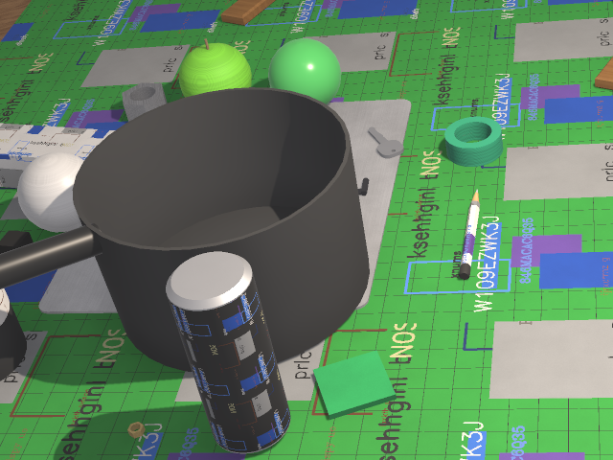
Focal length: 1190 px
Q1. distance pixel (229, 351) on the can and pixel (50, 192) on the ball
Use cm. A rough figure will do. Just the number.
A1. 31

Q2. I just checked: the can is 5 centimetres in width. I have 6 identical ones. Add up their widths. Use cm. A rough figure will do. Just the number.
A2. 30

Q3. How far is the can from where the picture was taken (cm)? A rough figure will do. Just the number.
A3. 69

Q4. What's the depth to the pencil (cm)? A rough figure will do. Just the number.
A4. 88

